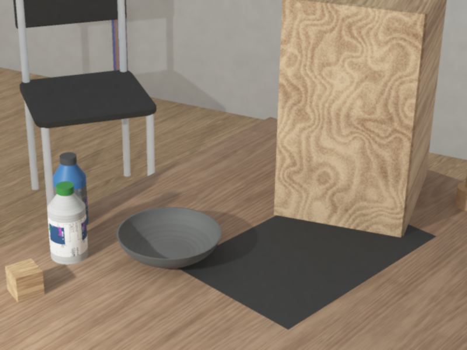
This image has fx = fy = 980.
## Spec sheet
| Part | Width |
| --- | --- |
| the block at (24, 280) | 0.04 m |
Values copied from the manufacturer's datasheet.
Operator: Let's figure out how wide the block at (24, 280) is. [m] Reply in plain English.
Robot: 0.04 m, as you mentioned.
